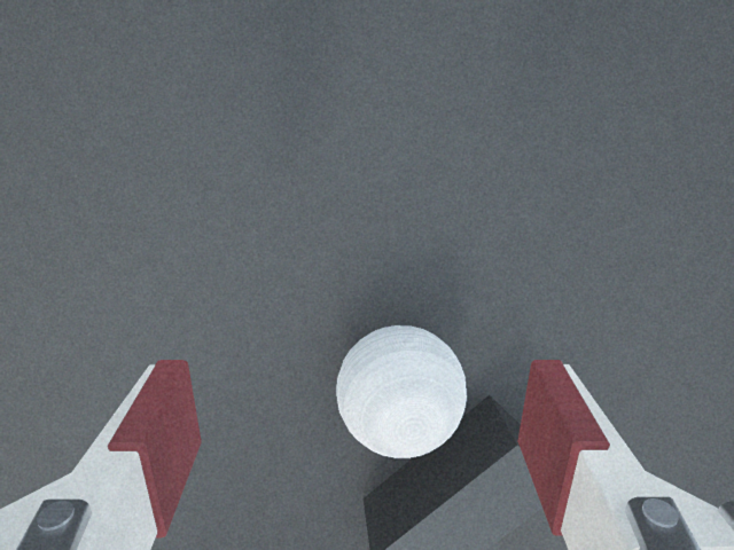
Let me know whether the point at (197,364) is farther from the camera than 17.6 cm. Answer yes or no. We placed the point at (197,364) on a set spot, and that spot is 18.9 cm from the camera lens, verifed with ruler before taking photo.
yes
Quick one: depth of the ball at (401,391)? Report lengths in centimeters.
It's 15.5 cm away.
